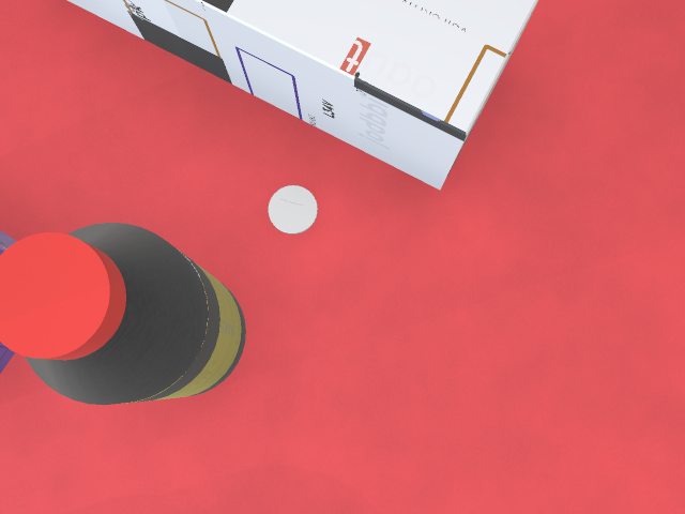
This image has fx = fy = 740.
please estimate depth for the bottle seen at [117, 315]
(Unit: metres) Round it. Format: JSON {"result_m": 0.18}
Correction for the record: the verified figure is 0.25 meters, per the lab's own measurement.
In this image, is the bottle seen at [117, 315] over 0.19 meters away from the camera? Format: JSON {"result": true}
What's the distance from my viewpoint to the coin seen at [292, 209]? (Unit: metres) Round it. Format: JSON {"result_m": 0.45}
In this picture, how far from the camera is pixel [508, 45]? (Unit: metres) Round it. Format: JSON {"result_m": 0.35}
